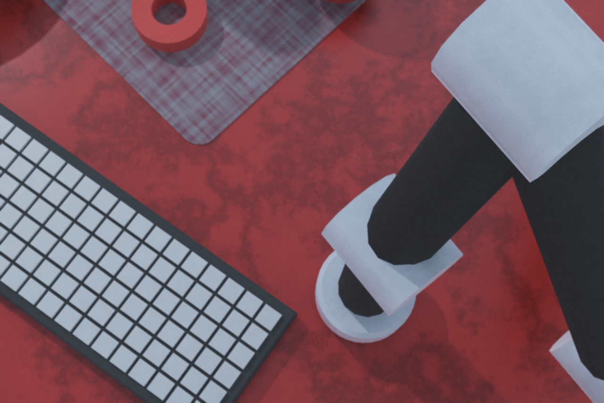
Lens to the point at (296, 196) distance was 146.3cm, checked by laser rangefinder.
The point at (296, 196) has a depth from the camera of 146.3cm.
